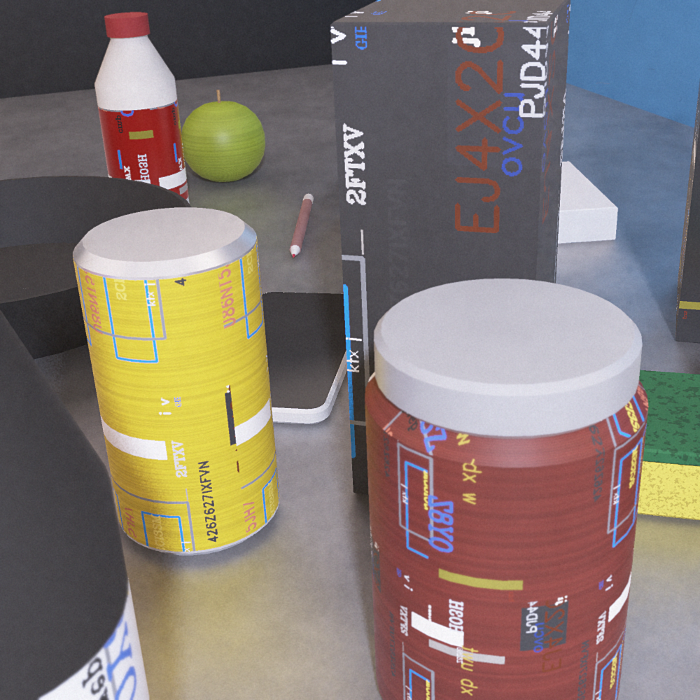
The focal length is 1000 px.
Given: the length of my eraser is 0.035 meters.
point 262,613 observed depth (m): 0.357
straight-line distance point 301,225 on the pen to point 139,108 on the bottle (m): 0.14
